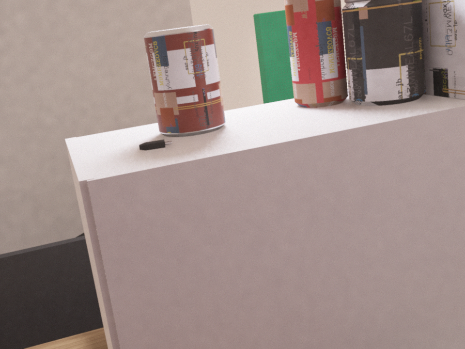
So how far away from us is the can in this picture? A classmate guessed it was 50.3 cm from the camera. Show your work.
True size ≈ 7.2 cm
Edges: (151, 86), (219, 77)
Size in pixels = √((219 − 151)² + (86 − 77)²) = 69 px
Focal length ≈ 590 px
Distance = focal length × true size / size in pixels = 590 × 7.2 / 69 = 61.6 cm
